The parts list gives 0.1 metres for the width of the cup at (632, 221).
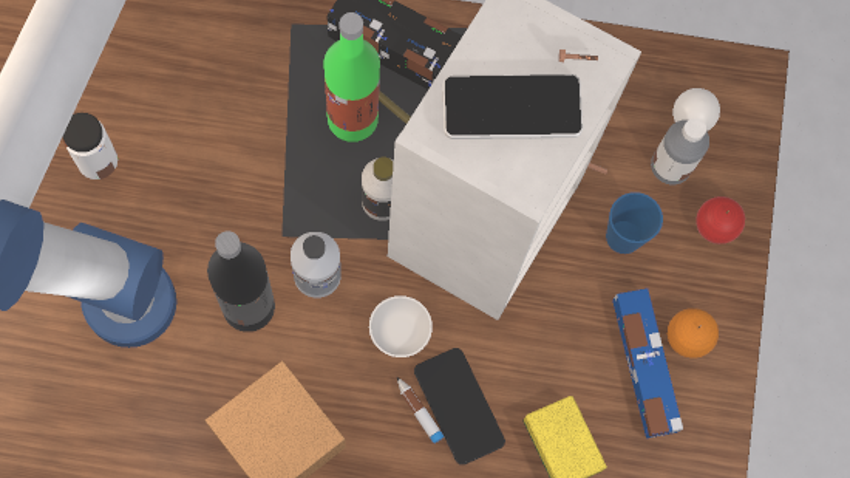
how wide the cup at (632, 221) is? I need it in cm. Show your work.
Physical span = 10.0 cm (as stated)
Answer: 10.0 cm
